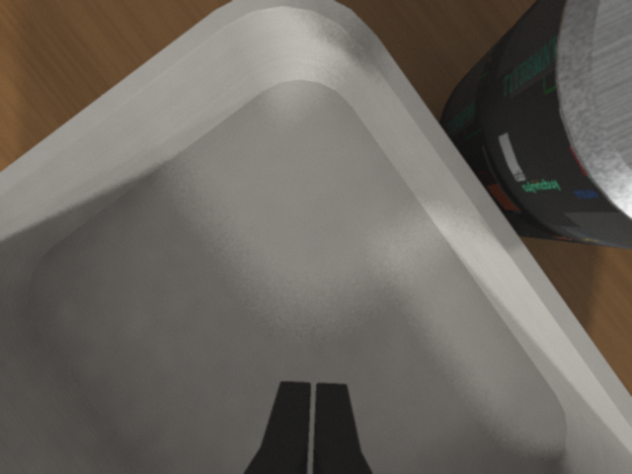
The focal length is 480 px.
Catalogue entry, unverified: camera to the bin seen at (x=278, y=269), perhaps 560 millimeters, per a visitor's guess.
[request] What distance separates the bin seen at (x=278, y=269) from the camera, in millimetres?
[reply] Close to 195 millimetres.
